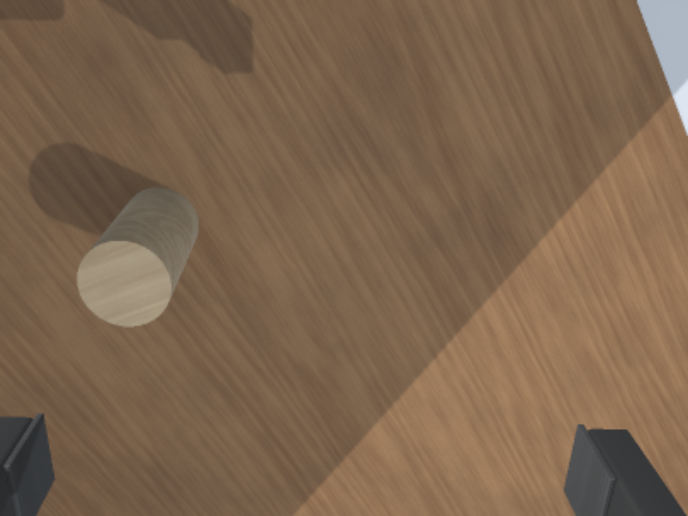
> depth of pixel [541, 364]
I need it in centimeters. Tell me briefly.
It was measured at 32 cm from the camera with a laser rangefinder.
According to the information above, 32 cm.
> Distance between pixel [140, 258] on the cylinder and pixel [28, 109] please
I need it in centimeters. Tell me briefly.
I get 9.3 cm.
